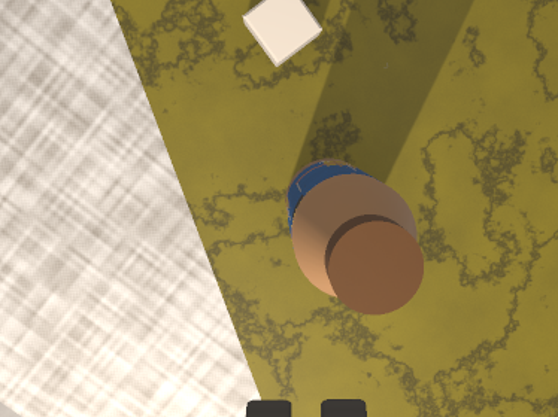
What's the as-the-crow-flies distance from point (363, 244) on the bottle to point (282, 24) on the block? 5.8 in.
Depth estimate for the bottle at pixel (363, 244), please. 7.3 in.
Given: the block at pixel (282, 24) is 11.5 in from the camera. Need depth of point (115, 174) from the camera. 13 in.
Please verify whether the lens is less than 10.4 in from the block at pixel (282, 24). No.
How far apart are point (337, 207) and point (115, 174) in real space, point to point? 6.3 in.
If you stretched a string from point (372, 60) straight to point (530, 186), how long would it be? 4.5 in.
